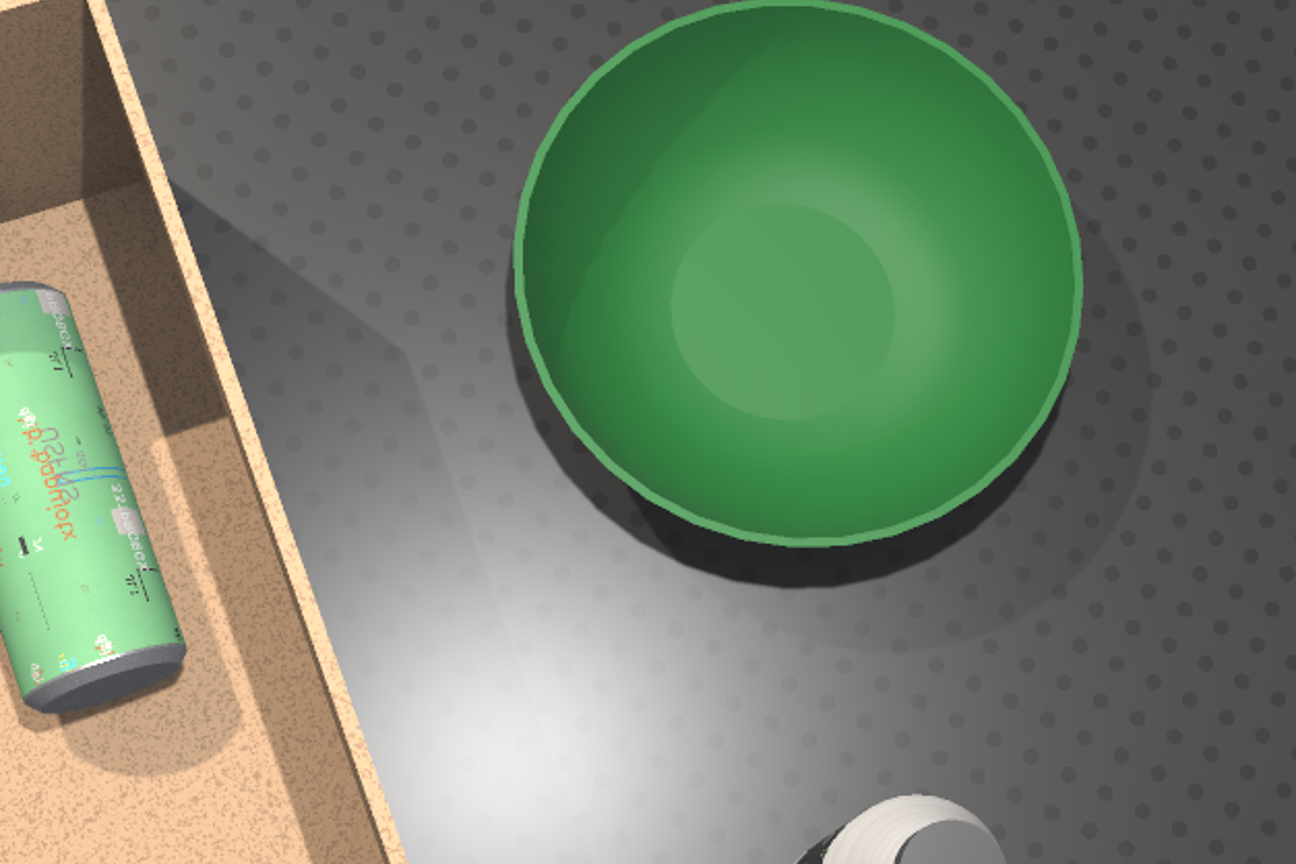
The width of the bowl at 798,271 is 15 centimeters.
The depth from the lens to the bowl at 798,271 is 73.7 centimeters.
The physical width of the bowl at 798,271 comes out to 15 centimeters.
